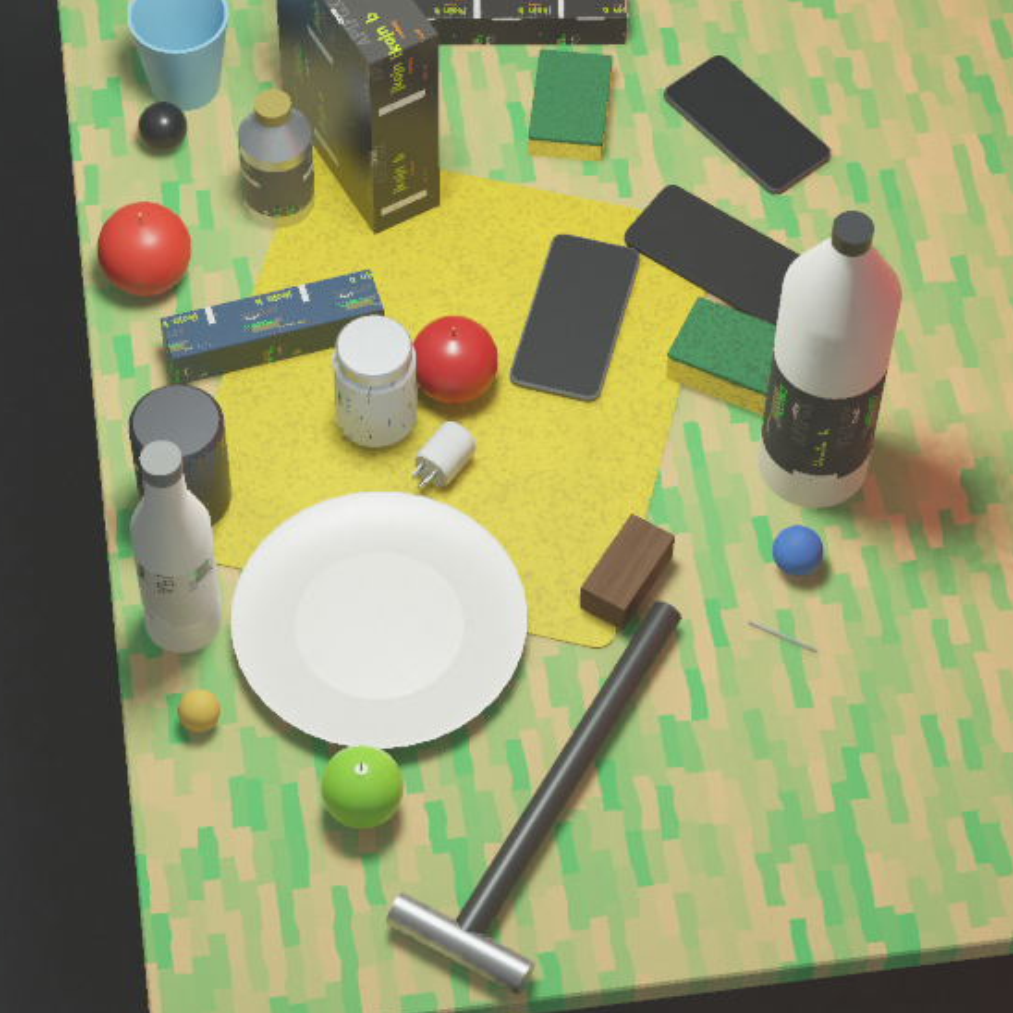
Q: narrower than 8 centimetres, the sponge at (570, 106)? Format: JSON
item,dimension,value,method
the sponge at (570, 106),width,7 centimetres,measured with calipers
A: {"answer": true}
